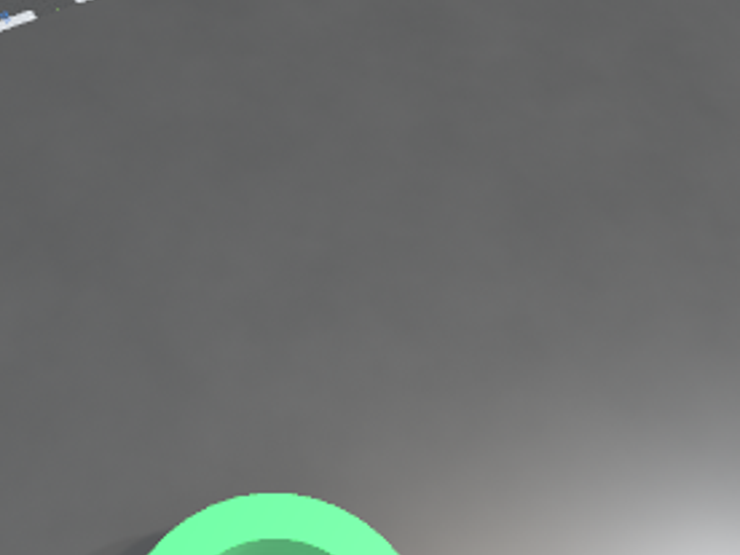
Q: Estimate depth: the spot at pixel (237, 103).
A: approx. 16.5 inches
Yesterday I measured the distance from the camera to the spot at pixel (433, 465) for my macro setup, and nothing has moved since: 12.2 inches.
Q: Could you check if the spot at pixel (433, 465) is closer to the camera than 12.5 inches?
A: yes
